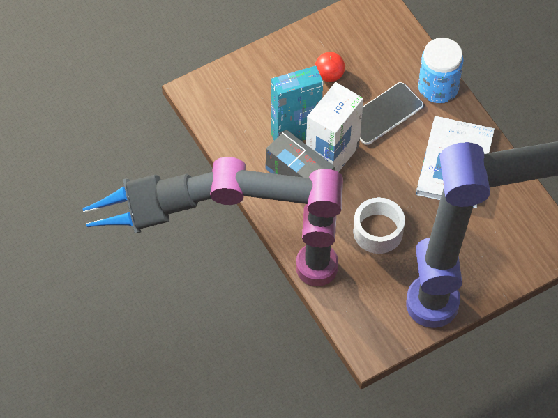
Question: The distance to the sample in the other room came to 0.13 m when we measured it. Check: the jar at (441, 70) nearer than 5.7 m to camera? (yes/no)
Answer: Yes.

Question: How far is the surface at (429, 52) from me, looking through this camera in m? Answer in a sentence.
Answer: It's about 4 m away.

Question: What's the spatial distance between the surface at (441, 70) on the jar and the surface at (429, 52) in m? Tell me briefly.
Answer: About 0.04 m.

